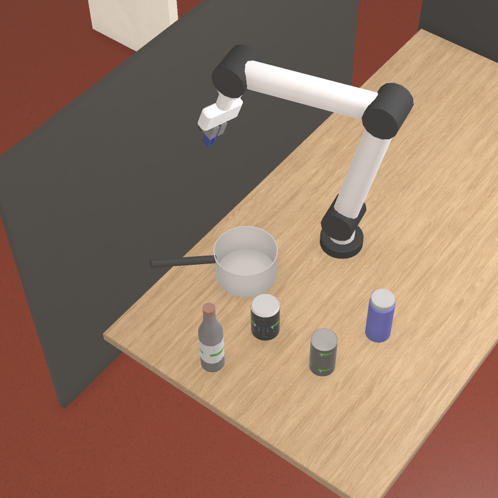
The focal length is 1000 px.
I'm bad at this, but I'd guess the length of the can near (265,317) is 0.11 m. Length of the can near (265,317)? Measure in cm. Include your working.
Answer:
Distance from the camera ≈ 252.5 cm
Edge pixels: (265, 293), (265, 340)
Apparent size = 340 − 293 = 47 px
True size = distance from the camera × apparent size / focal length = 252.5 × 47 / 1000 = 11.9 cm
